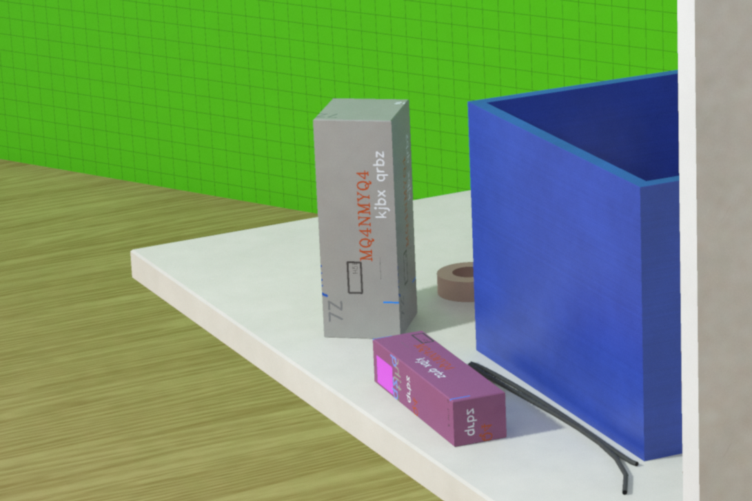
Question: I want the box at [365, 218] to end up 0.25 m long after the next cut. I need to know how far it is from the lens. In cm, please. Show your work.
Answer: True size: about 20.8 cm
Opposite edges: (360, 99), (370, 338)
Apparent size = sqrt((370 - 360)^2 + (338 - 99)^2) = 239 px
Focal length: about 2950 px
Distance = focal length * true size / apparent size = 2950 * 20.8 / 239 = 256.7 cm
